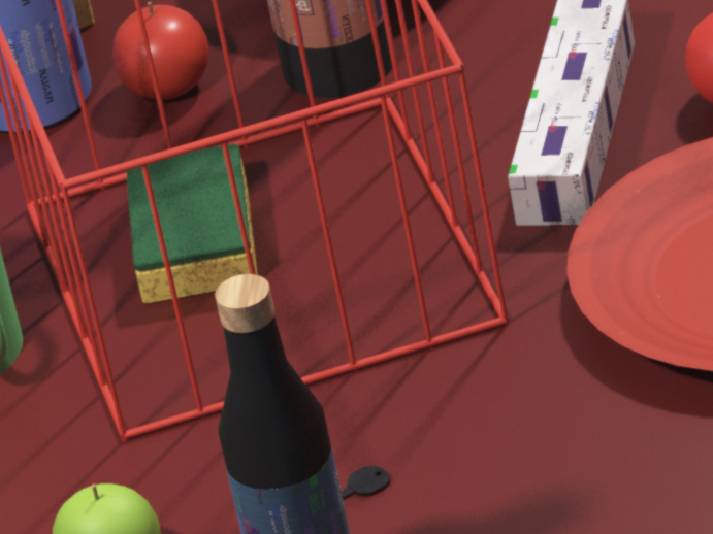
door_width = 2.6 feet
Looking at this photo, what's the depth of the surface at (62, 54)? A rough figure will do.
Roughly 10 feet.
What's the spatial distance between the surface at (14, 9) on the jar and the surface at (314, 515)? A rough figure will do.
Roughly 2 feet.
